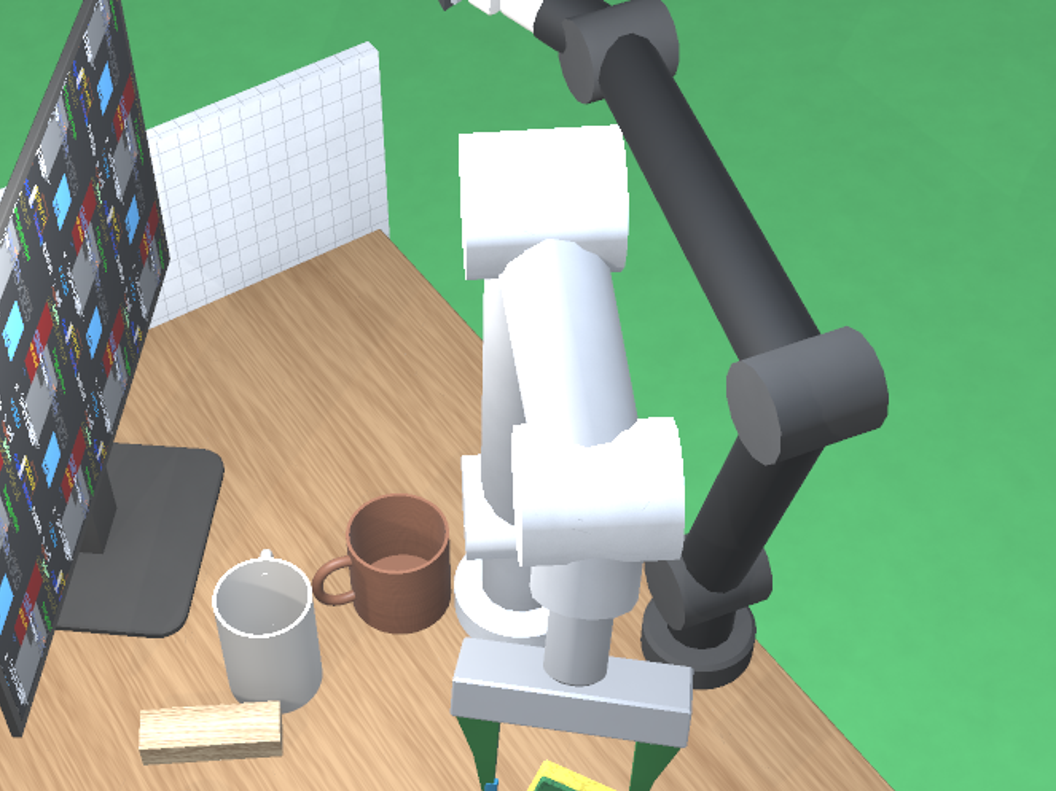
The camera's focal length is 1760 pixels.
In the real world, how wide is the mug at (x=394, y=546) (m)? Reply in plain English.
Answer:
Looks like 0.1 m.
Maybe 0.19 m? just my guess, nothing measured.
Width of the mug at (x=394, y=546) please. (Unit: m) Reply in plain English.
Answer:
About 0.1 m.
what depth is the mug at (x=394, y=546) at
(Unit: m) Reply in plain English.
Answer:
Looks like 1.58 m.
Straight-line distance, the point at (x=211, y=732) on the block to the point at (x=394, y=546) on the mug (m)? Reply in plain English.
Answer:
That's roughly 0.25 m.
